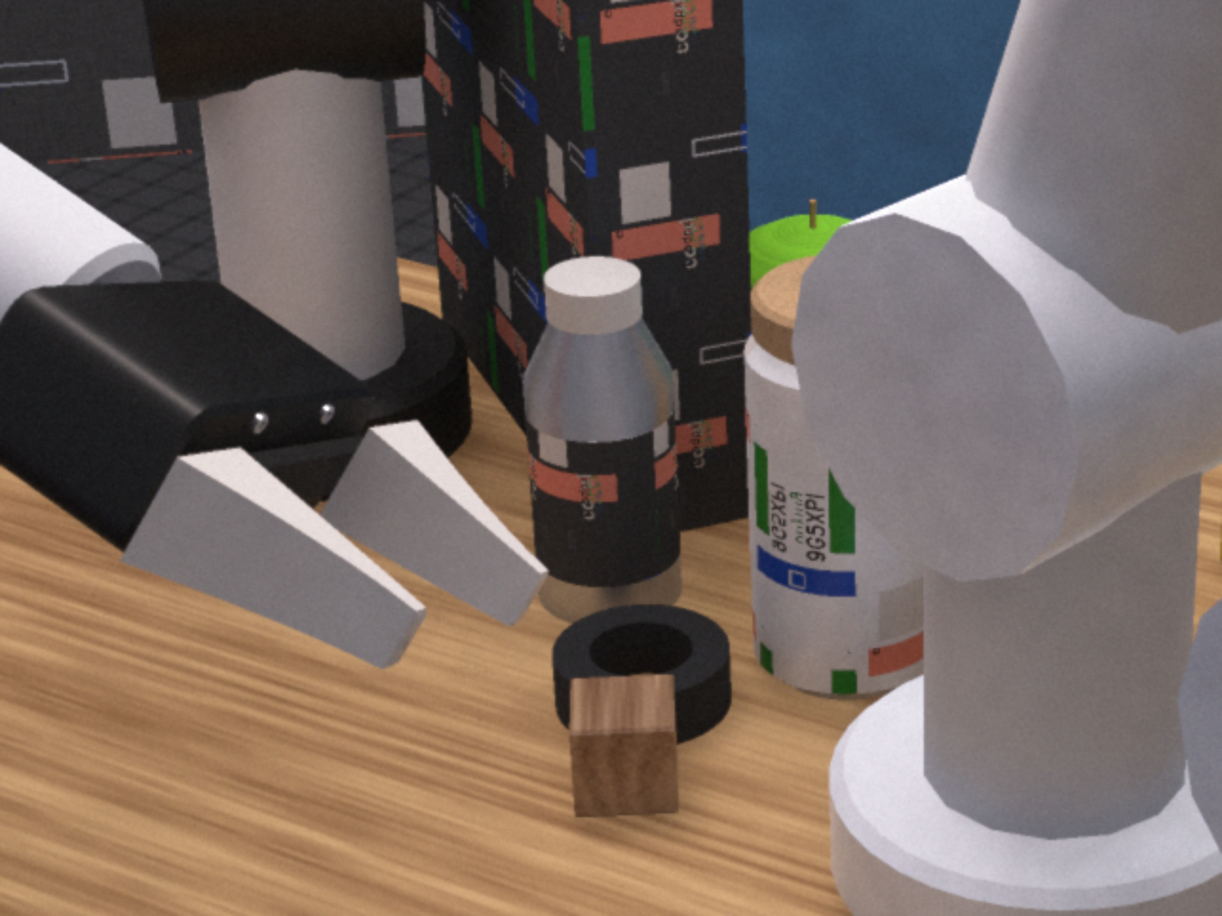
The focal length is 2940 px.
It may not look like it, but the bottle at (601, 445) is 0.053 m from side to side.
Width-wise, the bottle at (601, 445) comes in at 0.053 m.
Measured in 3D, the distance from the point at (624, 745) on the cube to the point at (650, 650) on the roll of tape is 0.091 m.
